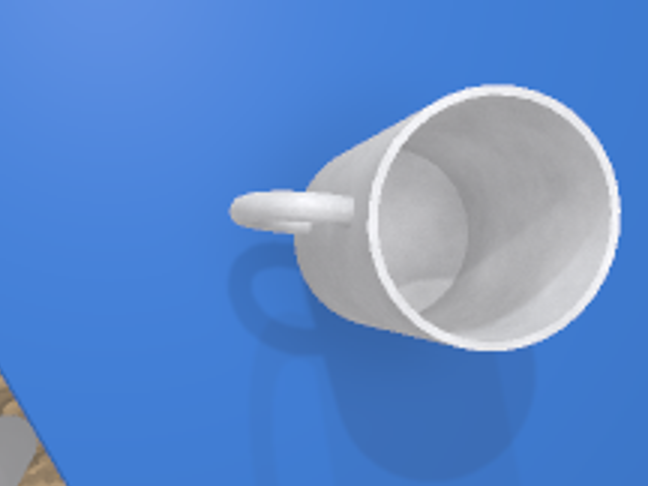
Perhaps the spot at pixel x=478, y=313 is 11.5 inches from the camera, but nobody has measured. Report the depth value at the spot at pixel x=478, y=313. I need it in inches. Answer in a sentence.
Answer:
The range from the camera to the spot at pixel x=478, y=313 is 12.7 inches.
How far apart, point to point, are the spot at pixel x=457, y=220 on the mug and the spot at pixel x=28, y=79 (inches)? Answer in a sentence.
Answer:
The Euclidean distance from the spot at pixel x=457, y=220 on the mug to the spot at pixel x=28, y=79 measures 7.9 inches.
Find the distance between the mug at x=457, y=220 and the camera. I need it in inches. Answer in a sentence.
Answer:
The camera depth at the mug at x=457, y=220 is 14.9 inches.
